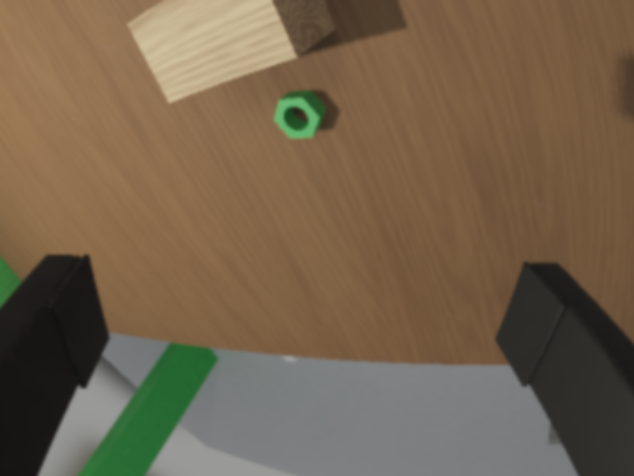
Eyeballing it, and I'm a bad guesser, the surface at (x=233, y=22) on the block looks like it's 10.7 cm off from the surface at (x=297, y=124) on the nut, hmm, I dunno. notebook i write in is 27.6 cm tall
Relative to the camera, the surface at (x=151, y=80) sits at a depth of 26.1 cm.
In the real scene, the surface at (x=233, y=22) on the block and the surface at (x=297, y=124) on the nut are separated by 9.1 cm, point to point.
